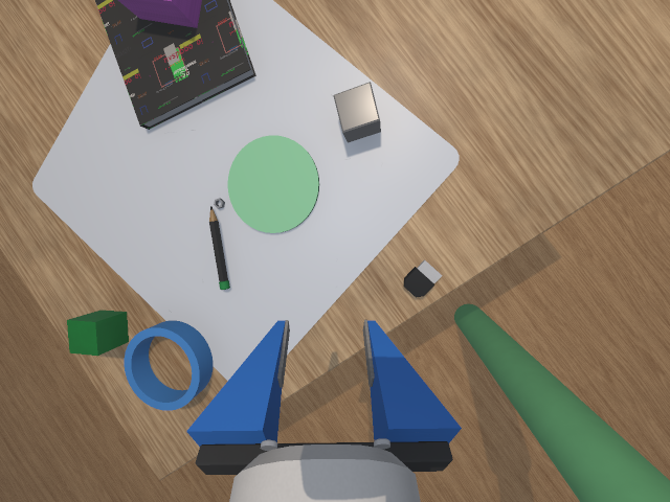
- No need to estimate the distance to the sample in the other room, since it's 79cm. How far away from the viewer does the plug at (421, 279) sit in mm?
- about 267 millimetres
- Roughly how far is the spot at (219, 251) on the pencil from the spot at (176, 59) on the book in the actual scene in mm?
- about 200 millimetres
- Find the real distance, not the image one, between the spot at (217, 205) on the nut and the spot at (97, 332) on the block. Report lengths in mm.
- about 190 millimetres
